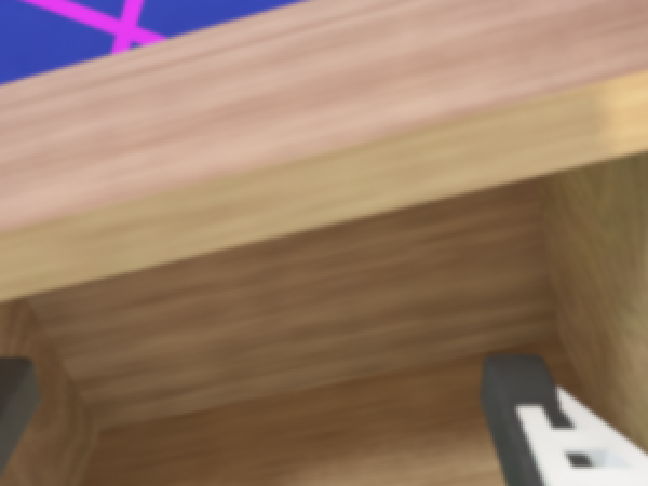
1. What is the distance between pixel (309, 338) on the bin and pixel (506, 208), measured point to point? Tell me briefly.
Approximately 2.1 in.
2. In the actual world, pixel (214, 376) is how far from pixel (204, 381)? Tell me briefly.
It's about 0.1 in.
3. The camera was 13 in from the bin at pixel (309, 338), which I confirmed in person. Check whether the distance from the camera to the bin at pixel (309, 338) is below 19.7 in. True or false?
true
